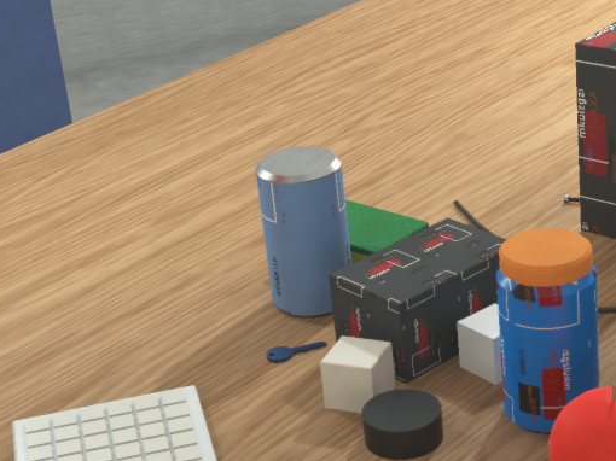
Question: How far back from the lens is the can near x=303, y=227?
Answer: 46.2 in

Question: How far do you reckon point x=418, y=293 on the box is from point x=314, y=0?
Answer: 149.1 in

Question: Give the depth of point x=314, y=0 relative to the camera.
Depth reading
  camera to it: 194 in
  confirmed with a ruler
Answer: 194 in

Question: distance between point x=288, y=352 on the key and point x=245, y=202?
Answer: 12 in

